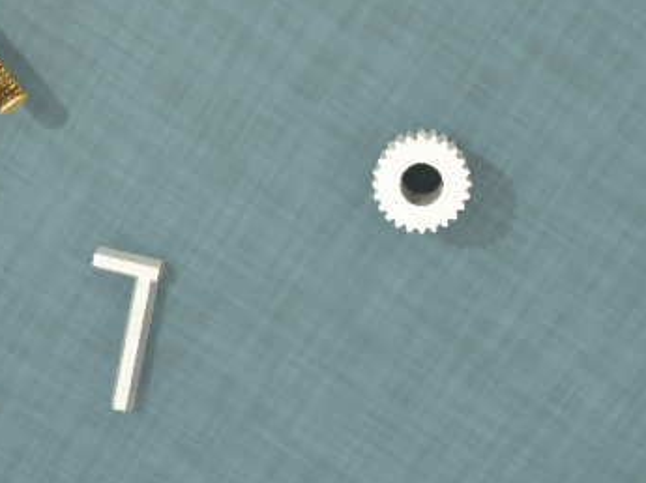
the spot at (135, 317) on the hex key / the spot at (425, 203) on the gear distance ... 0.099 m
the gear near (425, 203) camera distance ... 0.296 m
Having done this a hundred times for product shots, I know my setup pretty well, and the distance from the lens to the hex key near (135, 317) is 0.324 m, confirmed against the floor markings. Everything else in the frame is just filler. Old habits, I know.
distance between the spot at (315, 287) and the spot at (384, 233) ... 0.028 m
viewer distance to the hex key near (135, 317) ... 0.324 m
